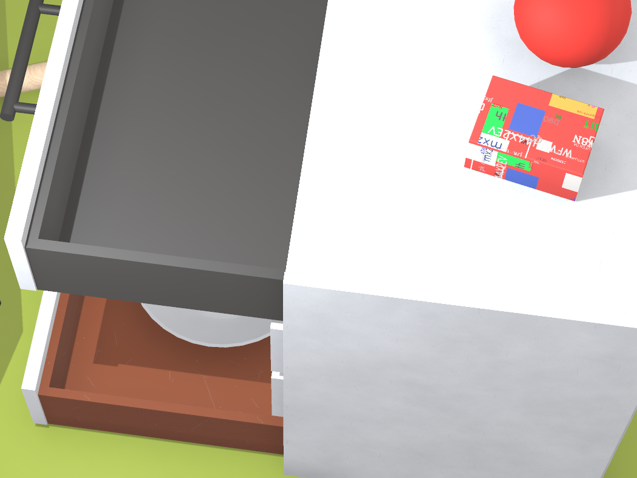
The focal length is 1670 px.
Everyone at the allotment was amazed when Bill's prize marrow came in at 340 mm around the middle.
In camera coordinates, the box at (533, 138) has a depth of 1140 mm.
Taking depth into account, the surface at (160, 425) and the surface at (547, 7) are 522 mm apart.
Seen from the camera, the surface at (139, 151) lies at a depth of 1279 mm.
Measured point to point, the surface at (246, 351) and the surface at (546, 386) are 369 mm apart.
